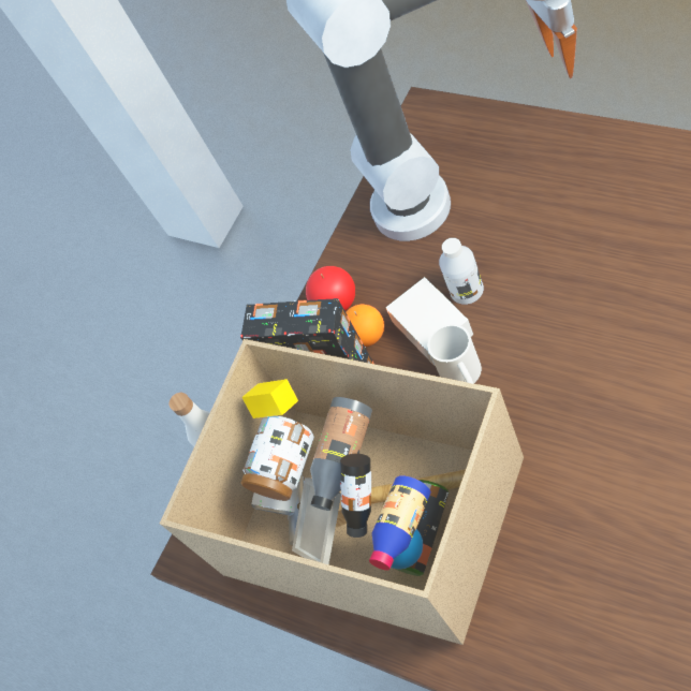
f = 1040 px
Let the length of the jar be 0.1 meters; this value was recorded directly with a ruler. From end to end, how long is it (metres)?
0.1
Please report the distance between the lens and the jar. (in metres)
1.3
